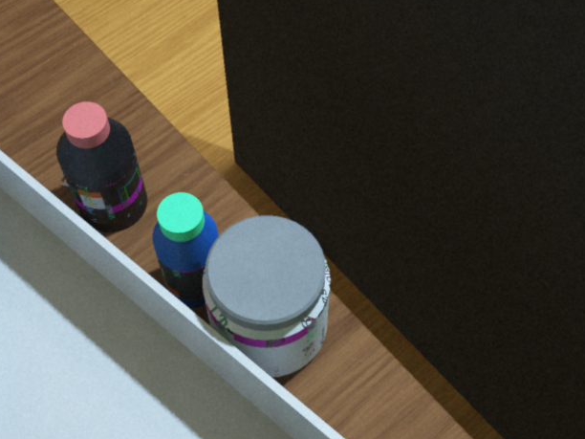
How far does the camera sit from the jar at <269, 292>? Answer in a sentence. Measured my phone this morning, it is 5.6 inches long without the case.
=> It's about 23.7 inches away.
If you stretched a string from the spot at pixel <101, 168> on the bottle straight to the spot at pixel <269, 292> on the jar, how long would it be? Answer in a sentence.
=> I'd say 6.1 inches.
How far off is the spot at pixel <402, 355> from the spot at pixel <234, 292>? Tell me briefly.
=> 32.3 inches or so.
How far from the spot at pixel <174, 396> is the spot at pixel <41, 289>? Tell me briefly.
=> approx 5.3 inches
